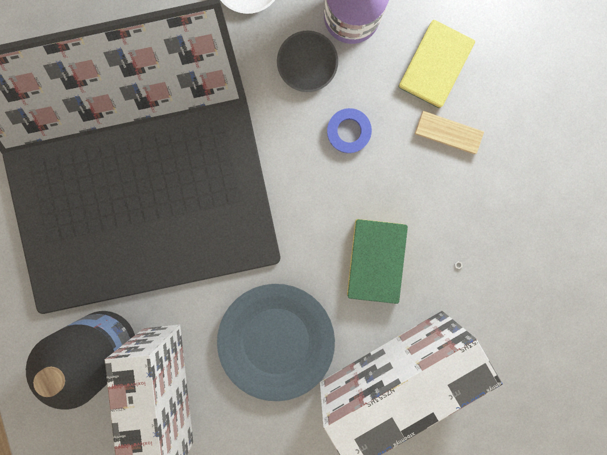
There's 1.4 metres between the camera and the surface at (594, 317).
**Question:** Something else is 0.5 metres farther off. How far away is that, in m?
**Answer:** 1.9 metres

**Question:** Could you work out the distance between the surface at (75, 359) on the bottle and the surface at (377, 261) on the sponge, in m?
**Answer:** approximately 0.421 metres

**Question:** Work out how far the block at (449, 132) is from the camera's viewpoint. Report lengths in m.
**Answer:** approximately 1.375 metres

